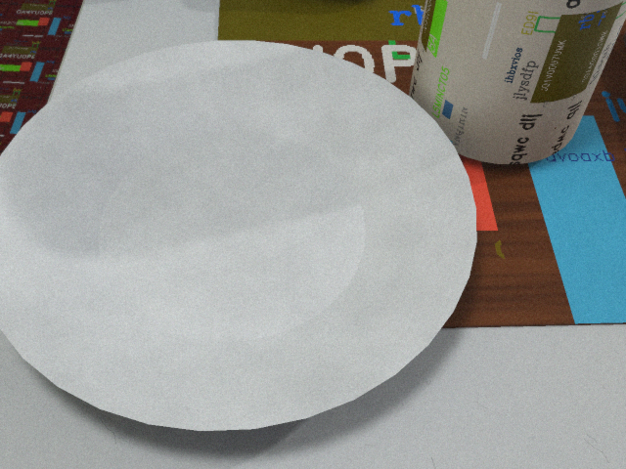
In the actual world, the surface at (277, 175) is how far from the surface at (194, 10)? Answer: ~0.12 meters
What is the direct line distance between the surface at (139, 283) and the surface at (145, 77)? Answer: ~0.094 meters
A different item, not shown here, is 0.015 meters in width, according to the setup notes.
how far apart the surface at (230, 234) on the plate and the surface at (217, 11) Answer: ~0.142 meters
